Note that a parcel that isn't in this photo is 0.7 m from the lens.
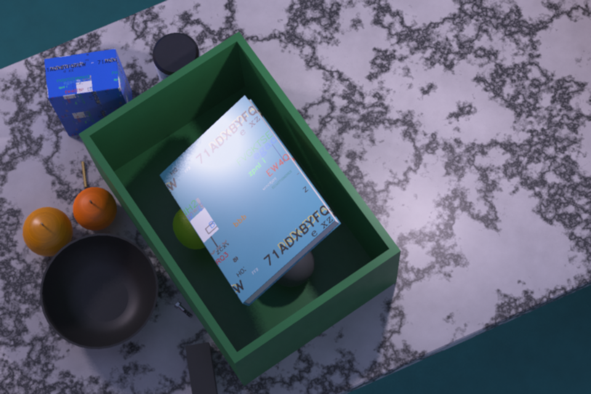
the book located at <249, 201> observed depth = 1.88 m
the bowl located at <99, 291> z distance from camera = 2.01 m
